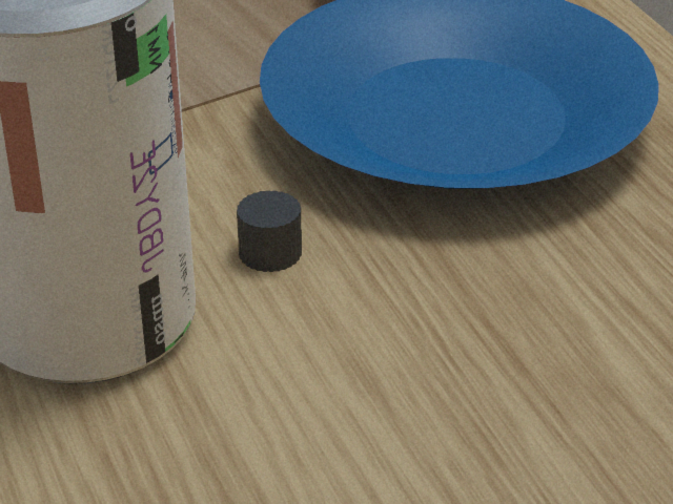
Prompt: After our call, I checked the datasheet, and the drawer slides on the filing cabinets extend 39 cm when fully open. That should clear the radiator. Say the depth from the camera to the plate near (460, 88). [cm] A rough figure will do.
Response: ~58 cm

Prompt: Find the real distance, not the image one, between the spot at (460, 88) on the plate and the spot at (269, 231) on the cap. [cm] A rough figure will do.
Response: ~12 cm

